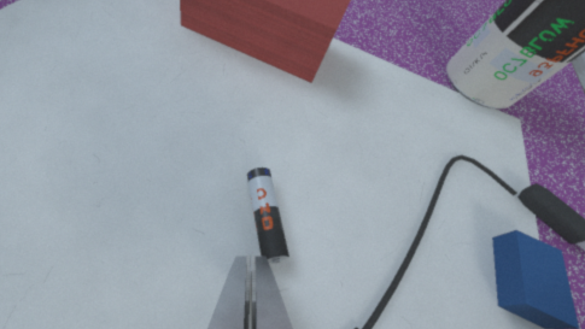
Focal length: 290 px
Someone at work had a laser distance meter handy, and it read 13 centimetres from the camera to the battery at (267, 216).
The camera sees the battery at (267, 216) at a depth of 13 centimetres.
